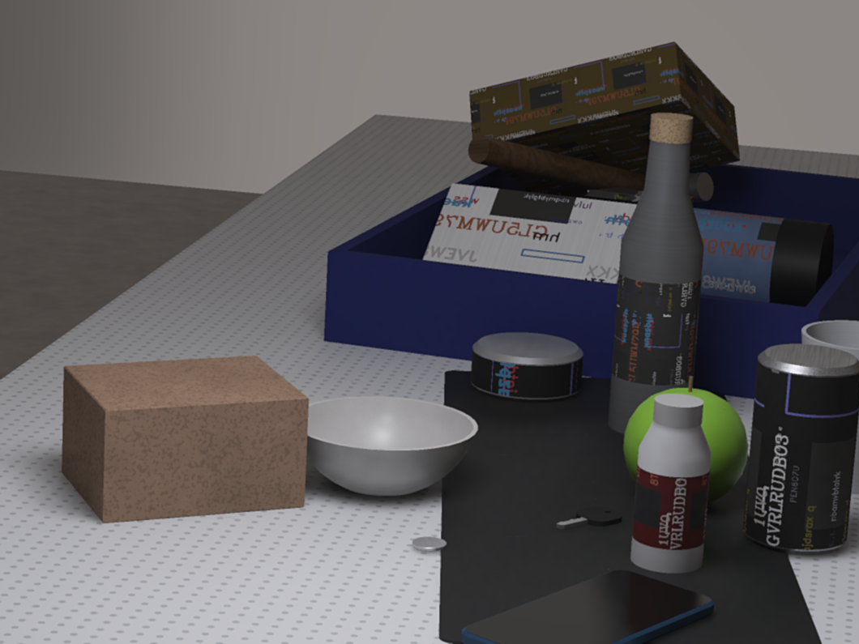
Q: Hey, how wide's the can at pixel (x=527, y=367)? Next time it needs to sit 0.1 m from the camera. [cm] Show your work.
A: Distance: about 184.3 cm
Opposite edges: (472, 364), (581, 371)
Apparent size = sqrt((581 - 472)^2 + (371 - 364)^2) = 109 px
Focal length: about 2430 px
Real size = distance * apparent size / focal length = 184.3 * 109 / 2430 = 8.3 cm
